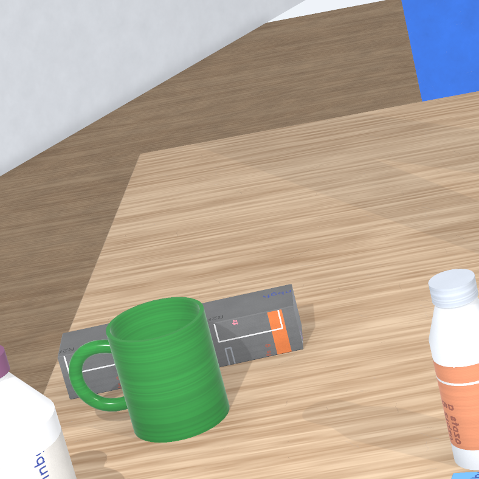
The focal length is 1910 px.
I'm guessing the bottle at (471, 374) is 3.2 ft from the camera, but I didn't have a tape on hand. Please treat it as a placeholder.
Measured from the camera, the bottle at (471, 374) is 4 ft away.
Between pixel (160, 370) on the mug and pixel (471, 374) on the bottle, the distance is 0.8 ft.
